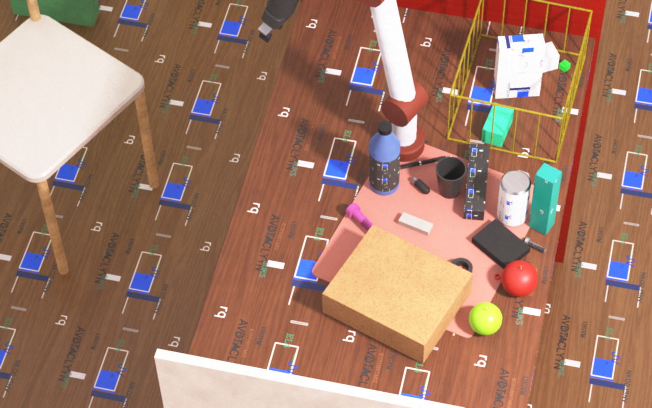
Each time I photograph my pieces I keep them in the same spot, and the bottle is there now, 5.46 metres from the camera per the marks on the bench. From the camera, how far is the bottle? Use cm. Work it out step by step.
Depth ≈ 546.0 cm, as given
There's nothing to calculate: the depth is 546.0 cm.
